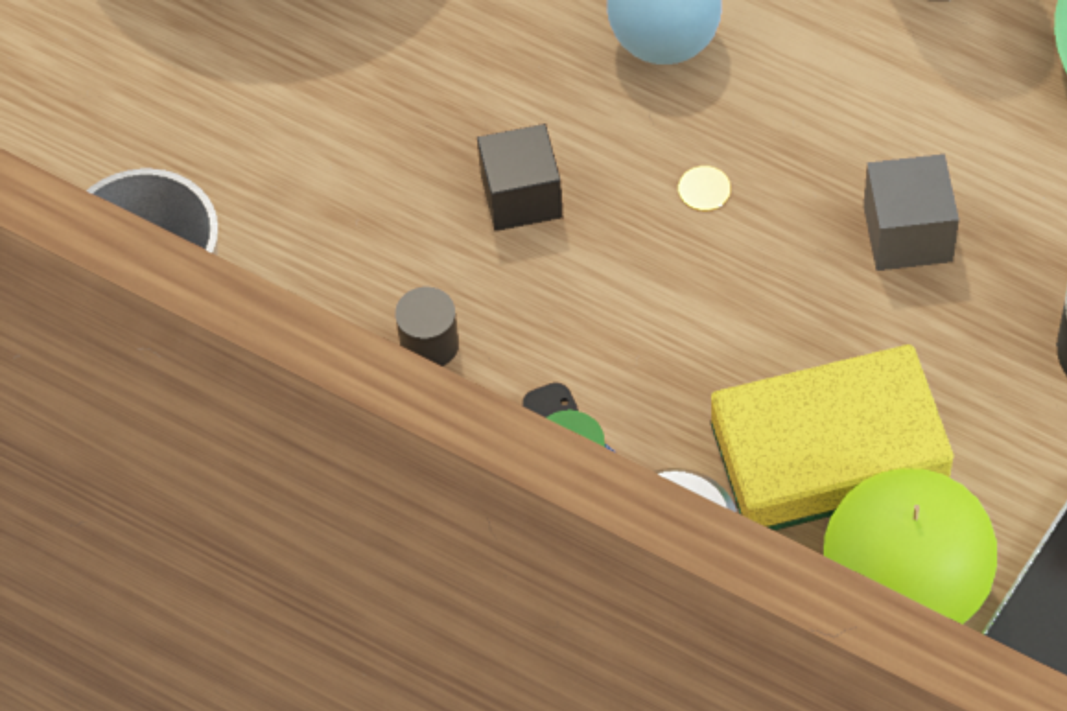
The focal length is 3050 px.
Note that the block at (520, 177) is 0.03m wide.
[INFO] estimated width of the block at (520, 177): 0.03m
